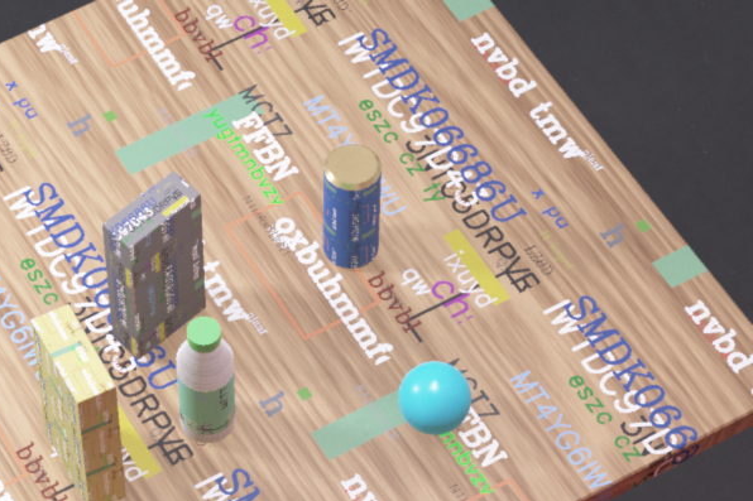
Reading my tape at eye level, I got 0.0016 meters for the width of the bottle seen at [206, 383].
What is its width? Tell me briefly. I think there's been a mix-up: it looks like 0.05 meters, not 0.0016 meters.
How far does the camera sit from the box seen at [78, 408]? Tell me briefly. The depth is 2.65 meters.
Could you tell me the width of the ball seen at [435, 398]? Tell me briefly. Something like 0.06 meters.
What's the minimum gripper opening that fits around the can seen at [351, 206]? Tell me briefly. I'd say 0.05 meters.
